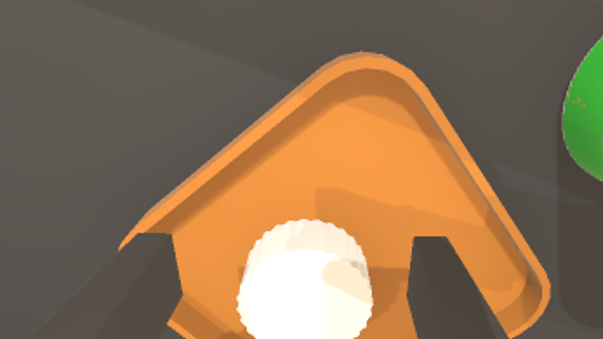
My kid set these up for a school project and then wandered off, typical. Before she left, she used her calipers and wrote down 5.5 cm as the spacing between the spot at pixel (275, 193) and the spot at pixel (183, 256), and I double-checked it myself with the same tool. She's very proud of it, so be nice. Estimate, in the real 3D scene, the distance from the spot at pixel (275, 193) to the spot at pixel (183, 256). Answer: 5.5 cm.
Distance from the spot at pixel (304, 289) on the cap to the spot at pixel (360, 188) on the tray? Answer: 5 cm.
